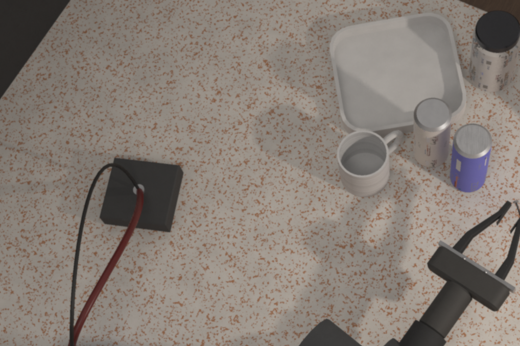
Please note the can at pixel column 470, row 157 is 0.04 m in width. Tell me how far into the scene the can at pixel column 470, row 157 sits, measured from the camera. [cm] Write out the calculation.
Physical size ~ 4.0 cm (as stated)
Edges: (452, 156), (489, 159)
Size in pixels = sqrt((489 - 452)**2 + (159 - 156)**2) = 37 px
Focal length ~ 1020 px
Distance = focal length * physical size / size in pixels = 1020 * 4.0 / 37 = 110.3 cm
